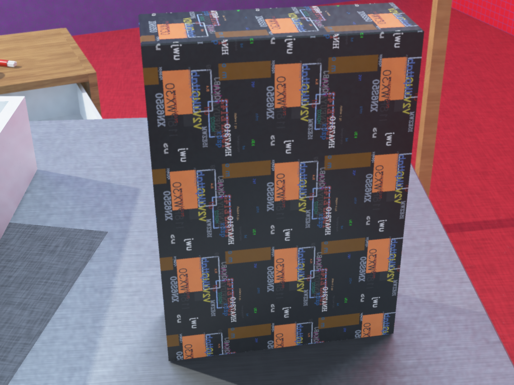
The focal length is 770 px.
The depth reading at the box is 17.7 inches.
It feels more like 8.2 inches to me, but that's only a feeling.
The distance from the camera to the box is 17.7 inches.
